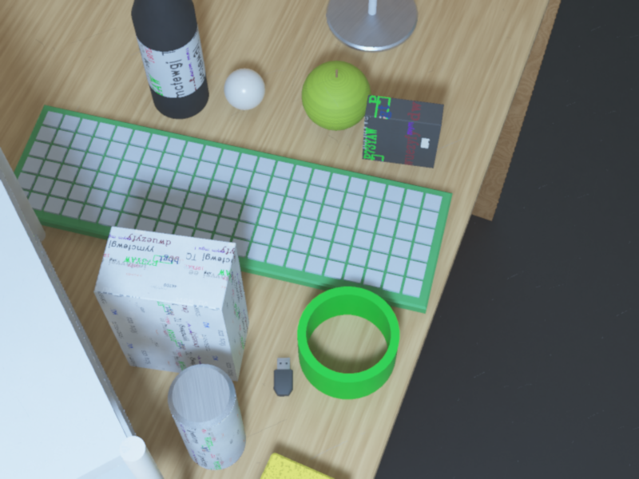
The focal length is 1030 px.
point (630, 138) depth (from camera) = 181.7 centimetres
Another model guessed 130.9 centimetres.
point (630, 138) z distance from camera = 181.7 centimetres
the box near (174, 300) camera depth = 79.8 centimetres
